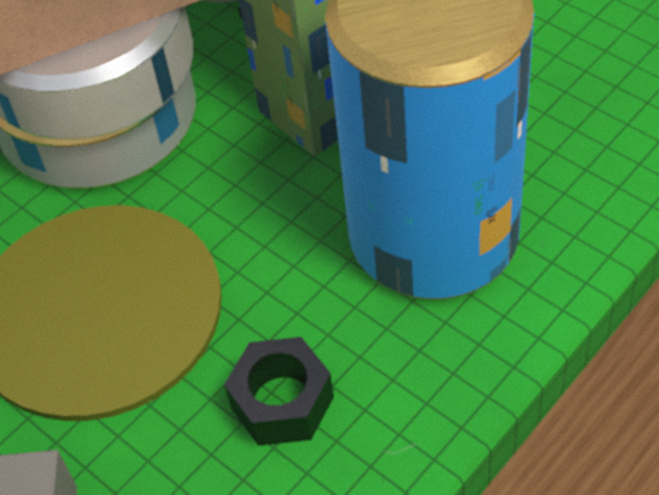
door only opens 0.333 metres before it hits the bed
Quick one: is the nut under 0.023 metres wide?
Nope
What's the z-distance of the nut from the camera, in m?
0.442 metres
